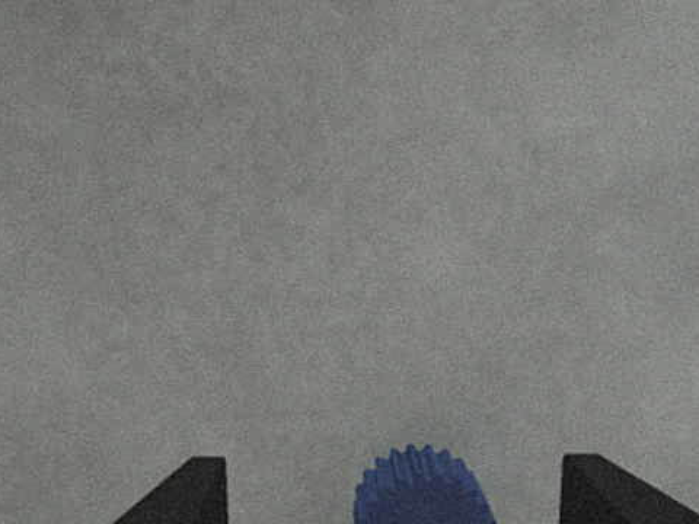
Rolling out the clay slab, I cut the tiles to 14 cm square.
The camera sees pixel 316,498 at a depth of 15 cm.
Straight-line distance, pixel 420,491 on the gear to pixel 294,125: 10 cm.
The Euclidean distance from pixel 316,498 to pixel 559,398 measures 7 cm.
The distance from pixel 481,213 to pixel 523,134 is 2 cm.
